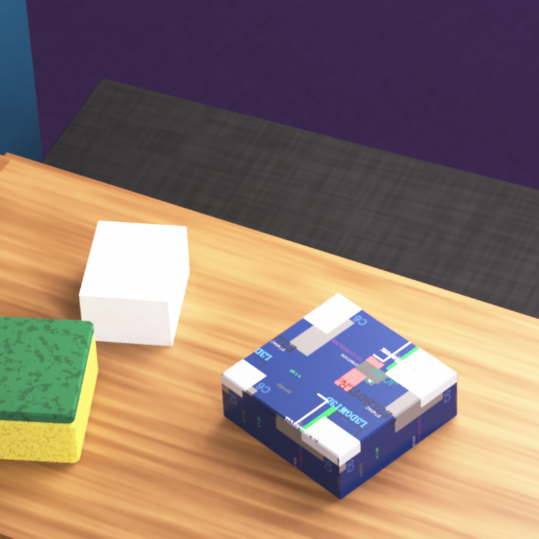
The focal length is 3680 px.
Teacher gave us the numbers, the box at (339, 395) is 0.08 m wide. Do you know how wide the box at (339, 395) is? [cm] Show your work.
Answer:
Physical span = 8.0 cm (as stated)
Answer: 8.0 cm
